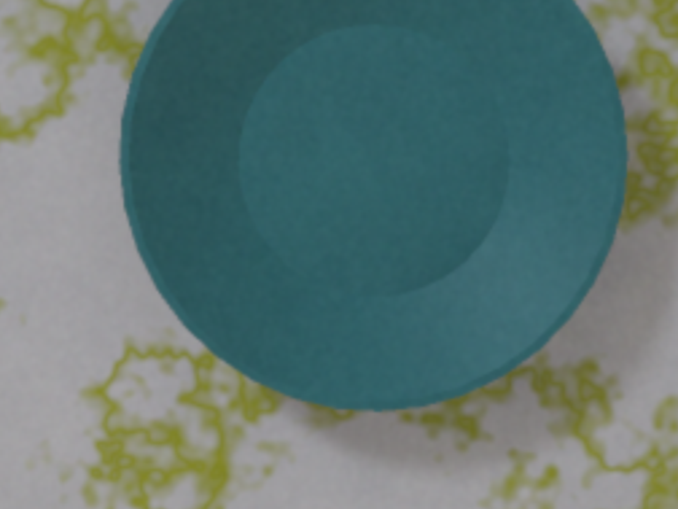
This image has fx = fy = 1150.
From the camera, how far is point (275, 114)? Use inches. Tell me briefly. The distance from the camera to point (275, 114) is 14.9 inches.
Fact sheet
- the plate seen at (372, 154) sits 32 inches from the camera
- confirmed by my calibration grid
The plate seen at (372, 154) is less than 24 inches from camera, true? No.
